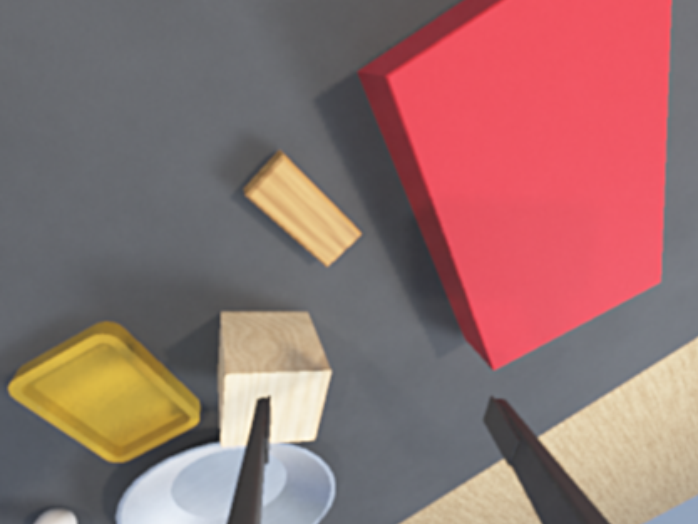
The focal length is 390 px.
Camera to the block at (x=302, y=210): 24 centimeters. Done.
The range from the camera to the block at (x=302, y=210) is 24 centimeters.
